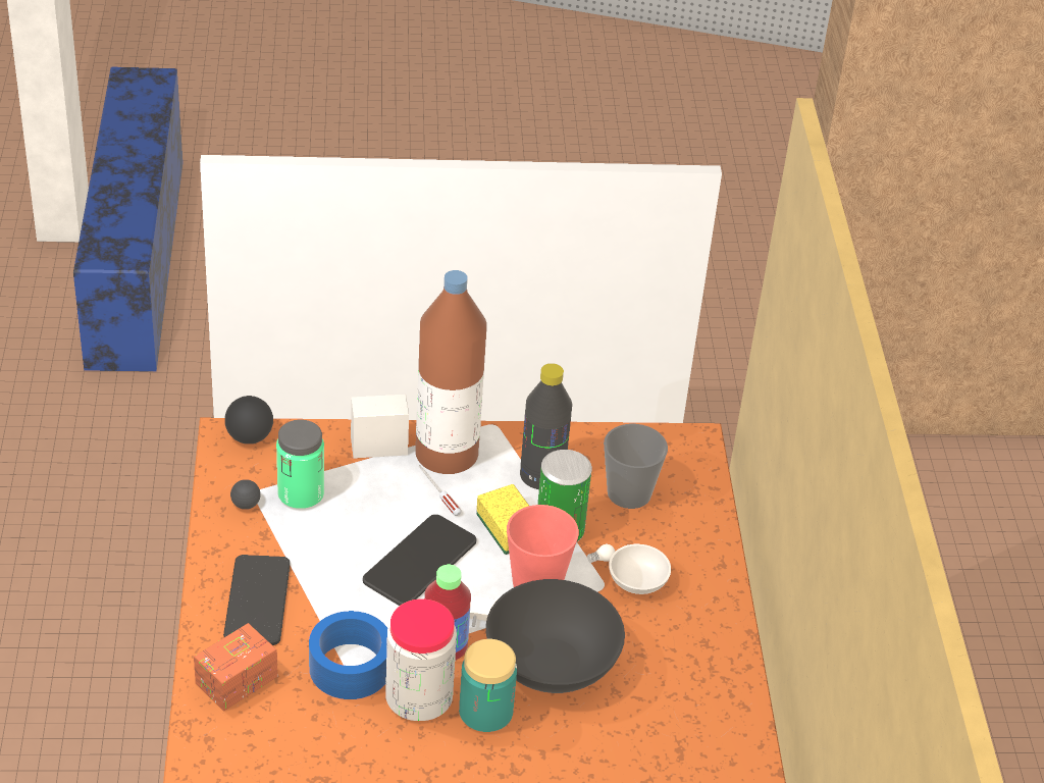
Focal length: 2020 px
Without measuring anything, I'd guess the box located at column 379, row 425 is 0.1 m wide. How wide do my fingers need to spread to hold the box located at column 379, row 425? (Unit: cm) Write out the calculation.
Distance from the camera ≈ 274.9 cm
Endpoints: (351, 426), (408, 426)
Span in the image = 408 − 351 = 57 px
Physical span = distance from the camera × span in the image / focal length = 274.9 × 57 / 2020 = 7.8 cm
